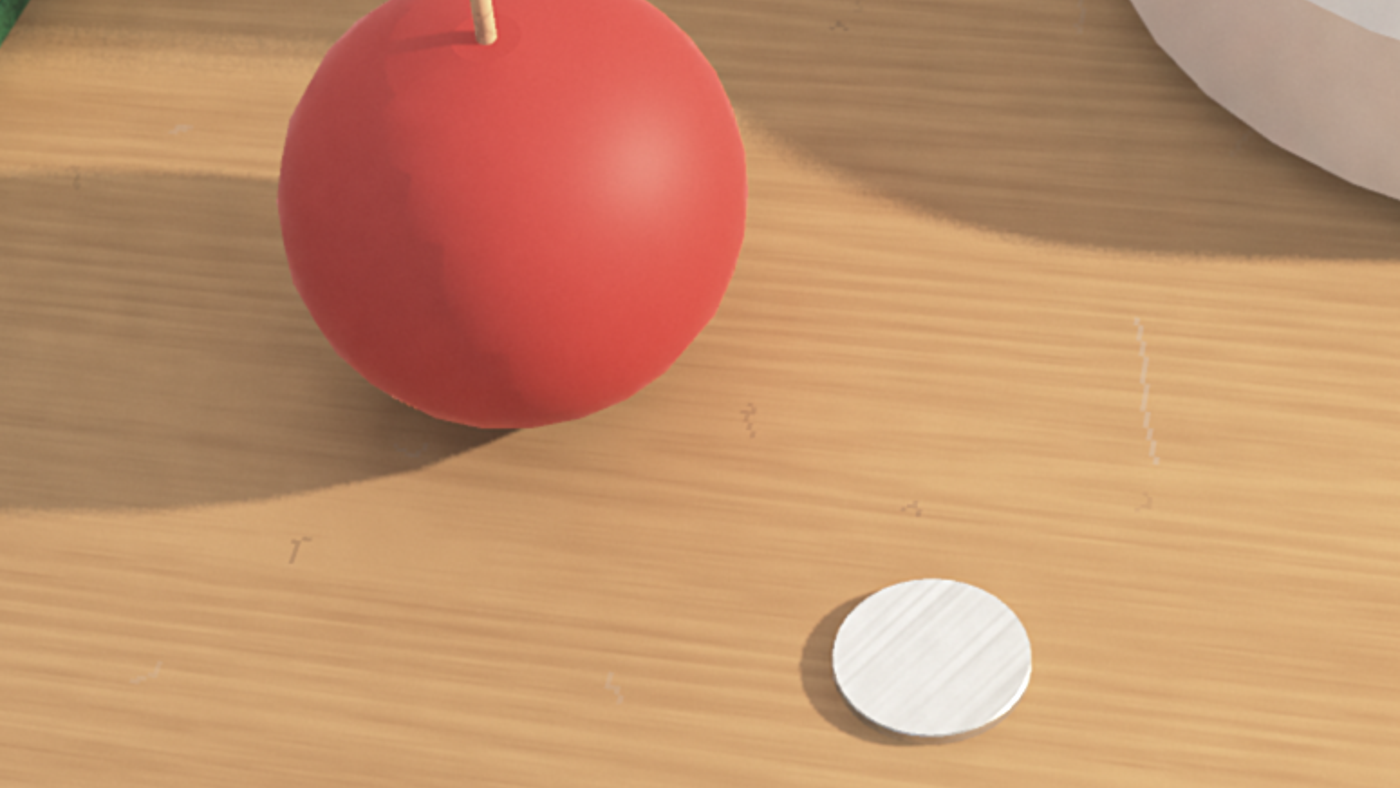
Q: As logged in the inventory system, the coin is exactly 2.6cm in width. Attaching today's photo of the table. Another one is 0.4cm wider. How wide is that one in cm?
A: 3cm
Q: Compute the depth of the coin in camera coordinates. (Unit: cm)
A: 45.6cm
